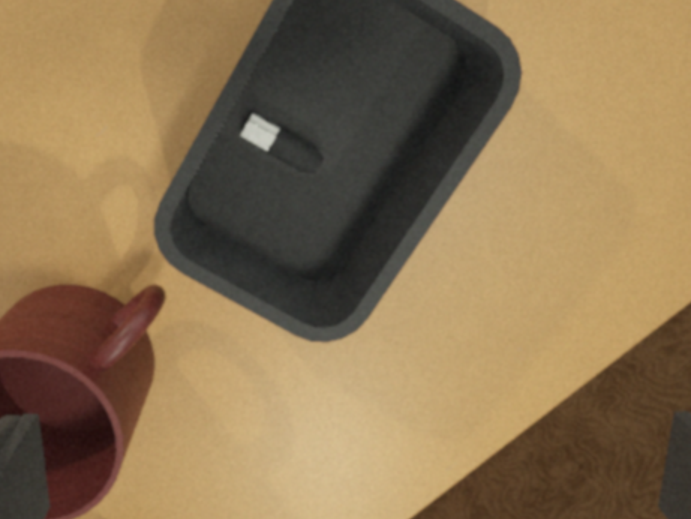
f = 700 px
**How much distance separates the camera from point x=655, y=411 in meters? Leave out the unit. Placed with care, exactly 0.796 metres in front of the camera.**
0.796

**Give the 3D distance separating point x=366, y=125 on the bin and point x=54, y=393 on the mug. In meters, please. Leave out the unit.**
0.222

